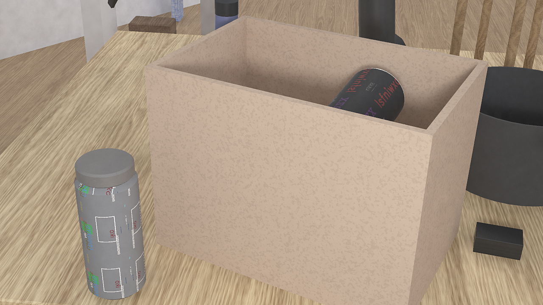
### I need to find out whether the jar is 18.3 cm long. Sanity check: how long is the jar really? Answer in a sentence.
It's 15.6 cm long.

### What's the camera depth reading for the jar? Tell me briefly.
Roughly 67.8 cm.

